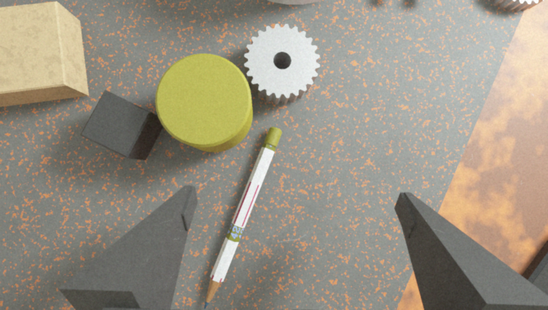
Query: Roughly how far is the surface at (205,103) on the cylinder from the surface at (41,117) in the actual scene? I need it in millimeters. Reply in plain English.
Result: About 112 millimeters, straight-line.
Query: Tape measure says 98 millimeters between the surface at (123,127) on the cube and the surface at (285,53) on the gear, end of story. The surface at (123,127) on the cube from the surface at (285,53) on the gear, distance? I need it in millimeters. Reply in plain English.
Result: From what you told me, 98 millimeters.
